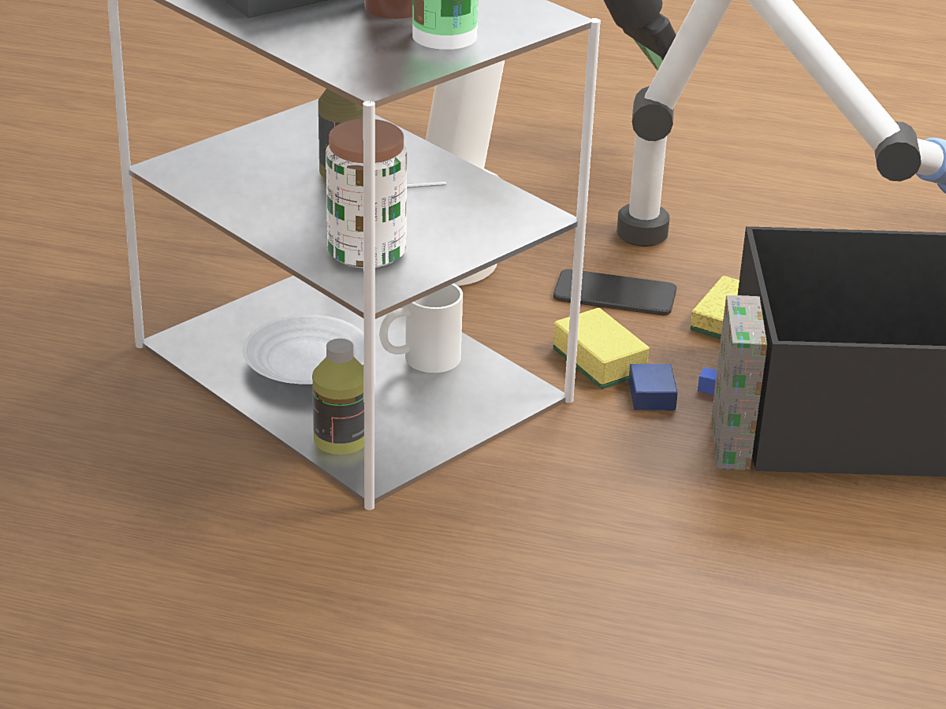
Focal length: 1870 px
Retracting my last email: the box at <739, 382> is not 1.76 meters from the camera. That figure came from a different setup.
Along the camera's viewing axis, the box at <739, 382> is 2.04 meters out.
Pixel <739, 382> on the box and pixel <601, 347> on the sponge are 0.24 meters apart.
